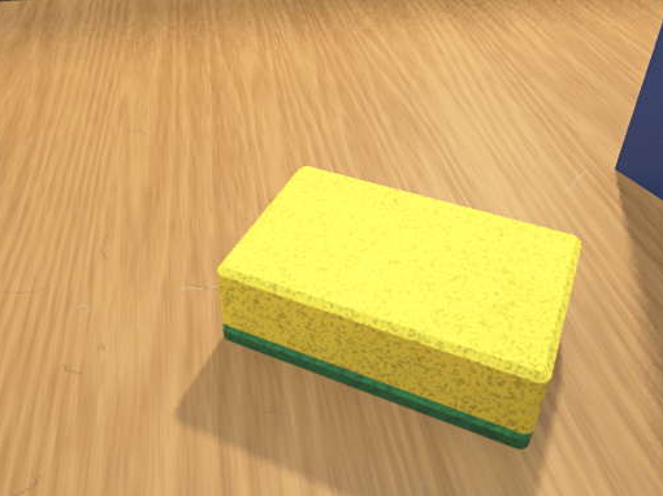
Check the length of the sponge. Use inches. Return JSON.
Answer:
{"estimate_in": 3.6}
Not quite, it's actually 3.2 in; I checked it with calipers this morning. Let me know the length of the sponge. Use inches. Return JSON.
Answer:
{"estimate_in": 3.2}
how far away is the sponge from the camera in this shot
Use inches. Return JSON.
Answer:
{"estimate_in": 6.7}
